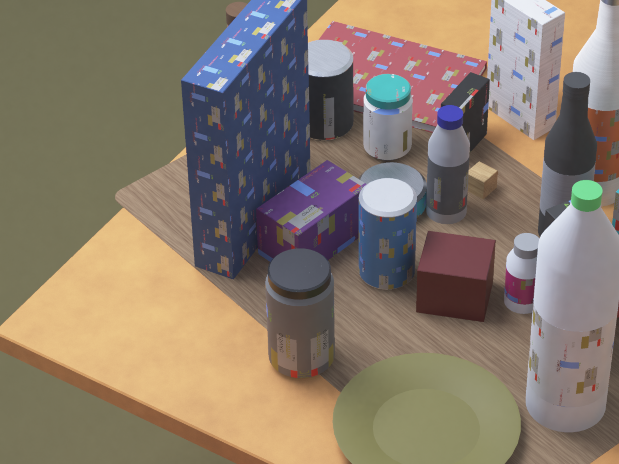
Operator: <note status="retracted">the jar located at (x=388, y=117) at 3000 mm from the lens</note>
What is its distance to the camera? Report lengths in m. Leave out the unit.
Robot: 2.49
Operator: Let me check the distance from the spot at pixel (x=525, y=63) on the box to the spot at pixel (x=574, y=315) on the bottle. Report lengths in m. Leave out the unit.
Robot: 0.51
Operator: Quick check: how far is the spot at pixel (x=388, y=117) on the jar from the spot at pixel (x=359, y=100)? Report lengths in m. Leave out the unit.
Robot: 0.13
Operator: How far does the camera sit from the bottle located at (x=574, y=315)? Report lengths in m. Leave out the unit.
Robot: 2.09
